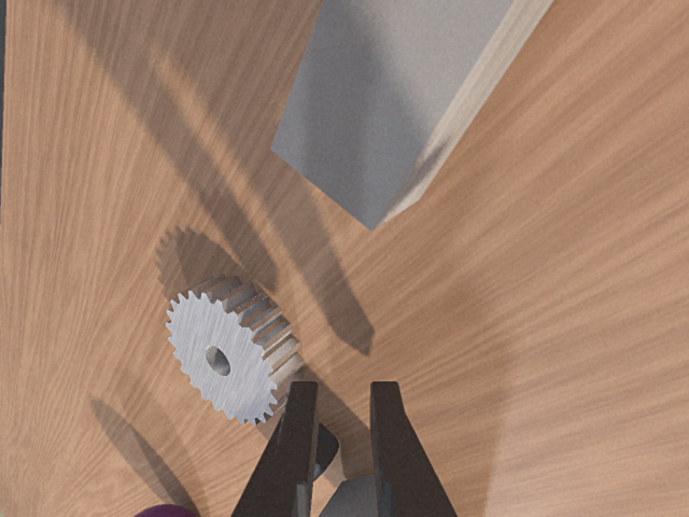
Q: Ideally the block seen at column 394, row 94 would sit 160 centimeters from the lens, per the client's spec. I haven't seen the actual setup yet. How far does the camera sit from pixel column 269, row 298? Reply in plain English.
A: Along the camera's viewing axis, pixel column 269, row 298 is 14.6 centimeters out.
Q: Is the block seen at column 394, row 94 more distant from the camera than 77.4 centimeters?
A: nope
